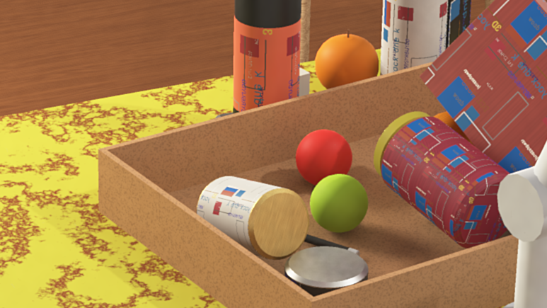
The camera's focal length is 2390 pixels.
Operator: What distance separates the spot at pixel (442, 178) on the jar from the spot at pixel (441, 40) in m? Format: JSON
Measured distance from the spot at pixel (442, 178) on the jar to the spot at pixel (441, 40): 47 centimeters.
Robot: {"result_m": 0.47}
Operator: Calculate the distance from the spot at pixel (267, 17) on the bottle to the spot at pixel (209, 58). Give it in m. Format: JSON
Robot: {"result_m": 2.66}
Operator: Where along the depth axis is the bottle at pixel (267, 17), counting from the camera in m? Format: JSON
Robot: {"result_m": 2.93}
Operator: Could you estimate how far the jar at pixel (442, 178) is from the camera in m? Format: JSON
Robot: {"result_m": 2.65}
